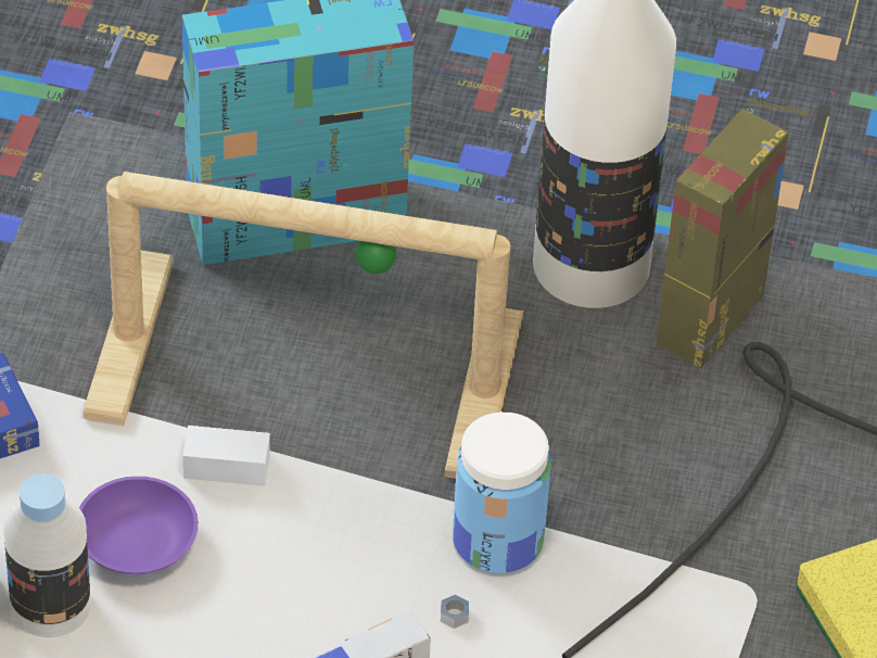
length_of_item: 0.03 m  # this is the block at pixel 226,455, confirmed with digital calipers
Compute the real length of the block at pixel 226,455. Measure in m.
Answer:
0.03 m
